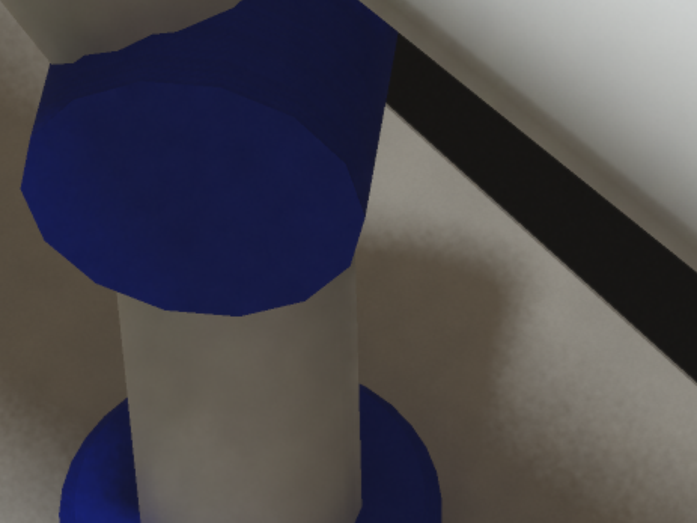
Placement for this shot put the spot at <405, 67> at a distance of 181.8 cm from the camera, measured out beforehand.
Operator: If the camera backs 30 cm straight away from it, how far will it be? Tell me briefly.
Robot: Going by the figure you gave, it's 211.8 cm.
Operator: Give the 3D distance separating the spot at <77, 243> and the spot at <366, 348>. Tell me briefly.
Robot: 20.7 cm
